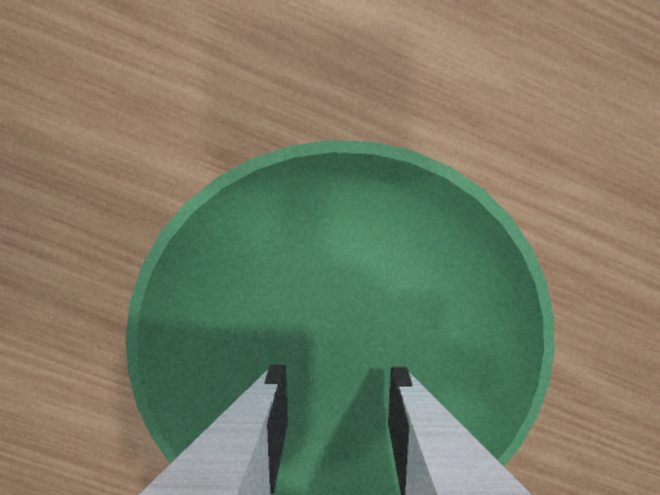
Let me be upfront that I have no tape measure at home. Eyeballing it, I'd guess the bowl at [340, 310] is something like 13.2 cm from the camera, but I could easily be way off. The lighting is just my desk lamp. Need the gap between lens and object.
12.1 cm

